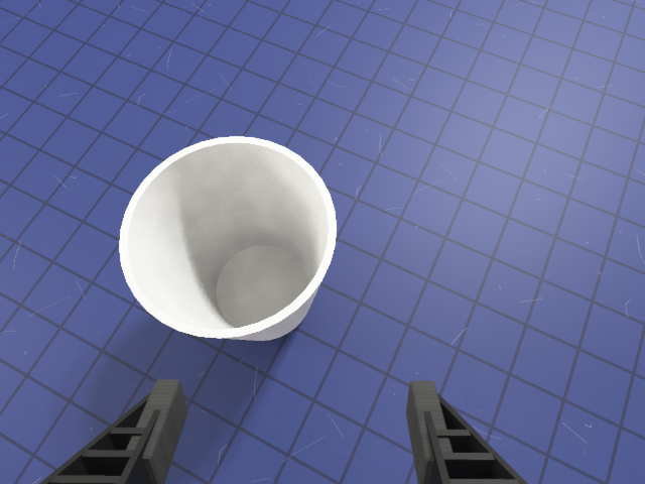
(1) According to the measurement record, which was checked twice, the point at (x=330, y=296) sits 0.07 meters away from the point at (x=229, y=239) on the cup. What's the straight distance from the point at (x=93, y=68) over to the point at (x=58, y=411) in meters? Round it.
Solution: 0.25
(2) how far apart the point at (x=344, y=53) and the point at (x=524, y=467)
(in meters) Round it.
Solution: 0.3
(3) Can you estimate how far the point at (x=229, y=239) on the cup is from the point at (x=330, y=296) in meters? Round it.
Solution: 0.07
